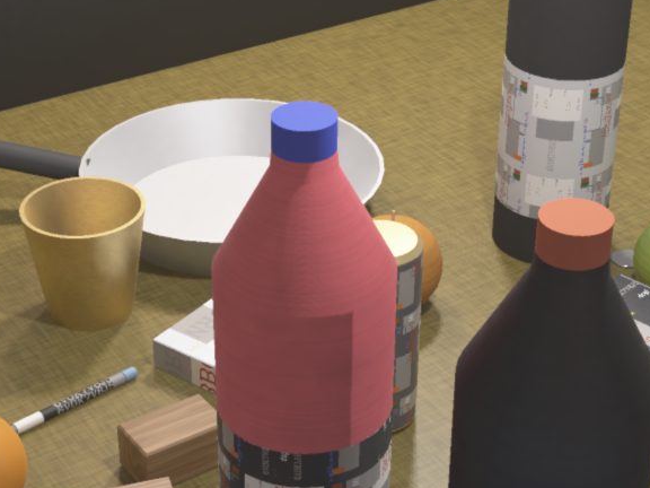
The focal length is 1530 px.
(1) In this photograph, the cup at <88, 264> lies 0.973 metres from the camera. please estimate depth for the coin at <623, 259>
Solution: Roughly 1.088 metres.
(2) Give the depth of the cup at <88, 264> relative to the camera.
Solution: 0.973 metres.
